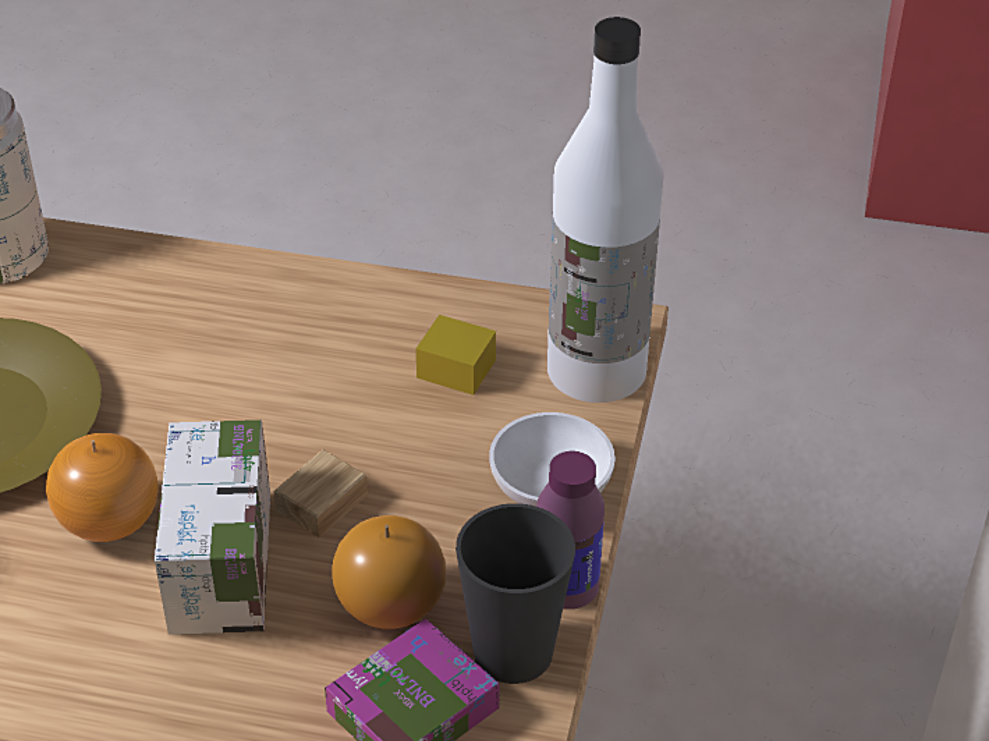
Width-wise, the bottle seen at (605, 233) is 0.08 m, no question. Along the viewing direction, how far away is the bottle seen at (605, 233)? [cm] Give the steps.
Real size ~ 8.0 cm (given)
Edge pixels: (553, 205), (659, 213)
Size in pixels = sqrt((659 - 553)**2 + (213 - 205)**2) = 106 px
Focal length ~ 1830 px
Distance = focal length * real size / size in pixels = 1830 * 8.0 / 106 = 138.1 cm
